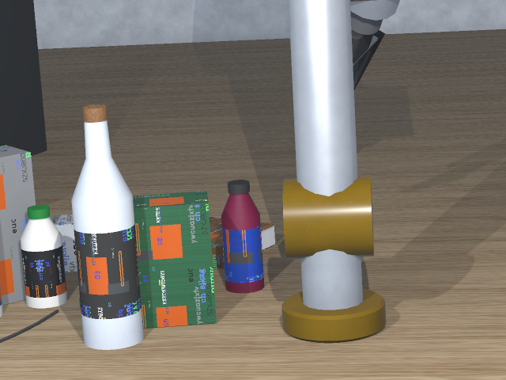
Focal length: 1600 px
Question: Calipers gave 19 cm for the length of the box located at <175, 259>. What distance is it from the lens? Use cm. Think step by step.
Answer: Real span = 19.0 cm (as stated)
Opposite edges: (170, 193), (179, 326)
Apparent span = sqrt((179 - 170)**2 + (326 - 193)**2) = 133 px
Depth = focal length * real span / apparent span = 1600 * 19.0 / 133 = 228.6 cm
